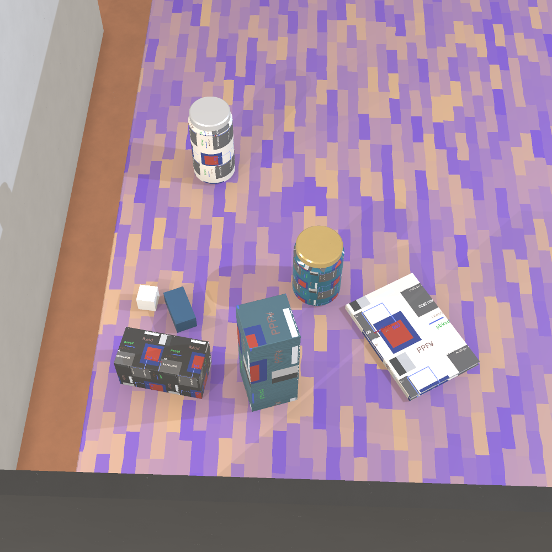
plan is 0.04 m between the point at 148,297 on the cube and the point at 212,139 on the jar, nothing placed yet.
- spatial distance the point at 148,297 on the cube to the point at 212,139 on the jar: 0.29 m
